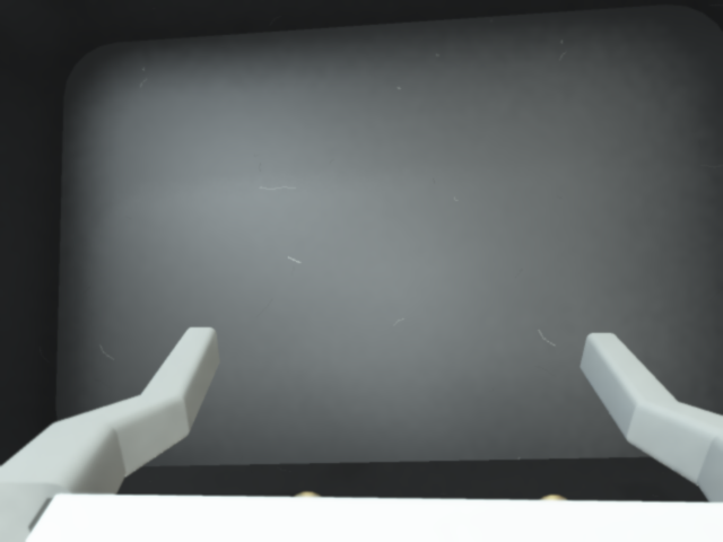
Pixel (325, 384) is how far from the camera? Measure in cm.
19.2
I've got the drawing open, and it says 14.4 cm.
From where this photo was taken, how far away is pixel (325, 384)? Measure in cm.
14.4
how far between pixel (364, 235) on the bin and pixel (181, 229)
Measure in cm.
5.2
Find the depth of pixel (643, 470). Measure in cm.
12.5
